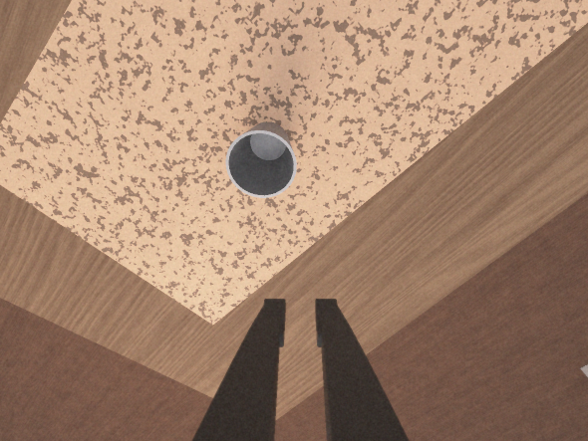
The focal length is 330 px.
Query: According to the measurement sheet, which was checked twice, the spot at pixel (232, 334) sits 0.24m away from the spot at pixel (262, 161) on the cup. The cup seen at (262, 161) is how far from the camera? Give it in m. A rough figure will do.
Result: approximately 0.31m
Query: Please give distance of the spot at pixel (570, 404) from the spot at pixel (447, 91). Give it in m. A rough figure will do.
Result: approximately 1.69m
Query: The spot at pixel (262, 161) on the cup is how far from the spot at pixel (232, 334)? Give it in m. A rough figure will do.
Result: 0.24m
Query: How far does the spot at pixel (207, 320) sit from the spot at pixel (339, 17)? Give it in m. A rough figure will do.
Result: approximately 0.35m
